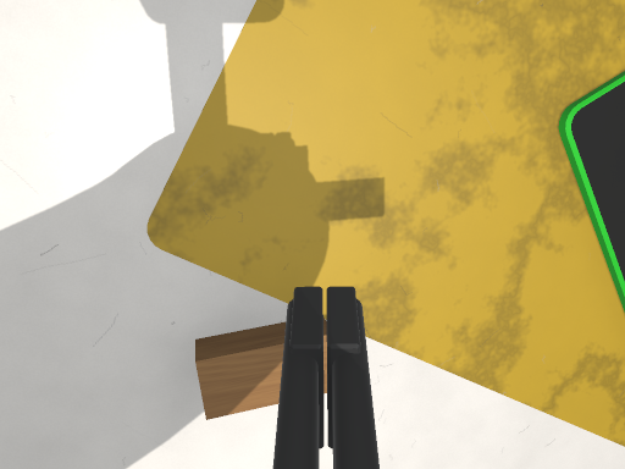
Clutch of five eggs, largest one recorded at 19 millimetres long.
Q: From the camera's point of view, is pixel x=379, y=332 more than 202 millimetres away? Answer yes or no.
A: Yes.
